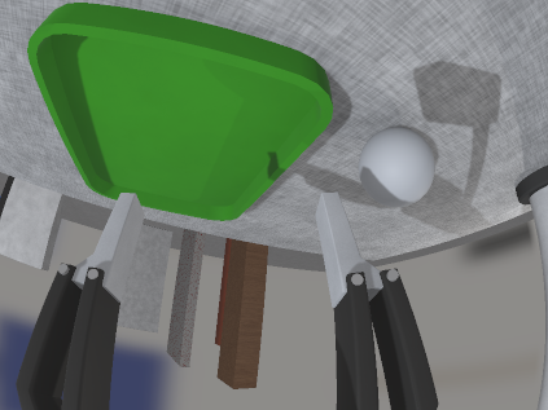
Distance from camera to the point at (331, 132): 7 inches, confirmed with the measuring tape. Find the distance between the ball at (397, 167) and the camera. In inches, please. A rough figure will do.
6
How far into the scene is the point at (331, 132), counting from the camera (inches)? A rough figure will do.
7
